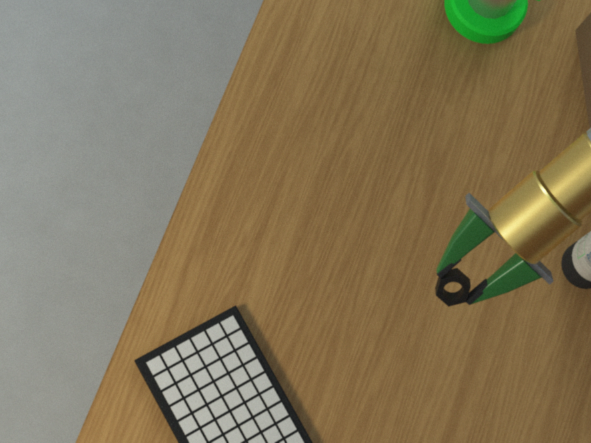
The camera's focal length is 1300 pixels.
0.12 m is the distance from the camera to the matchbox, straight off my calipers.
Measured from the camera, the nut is 1.34 m away.
